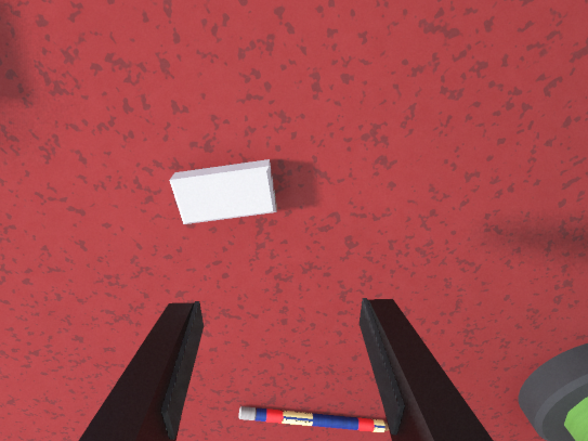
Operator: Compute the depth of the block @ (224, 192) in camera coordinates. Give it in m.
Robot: 0.14
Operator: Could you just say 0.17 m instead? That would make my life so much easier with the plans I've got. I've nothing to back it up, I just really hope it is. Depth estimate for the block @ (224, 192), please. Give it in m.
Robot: 0.14
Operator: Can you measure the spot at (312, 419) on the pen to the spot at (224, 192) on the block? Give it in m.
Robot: 0.18
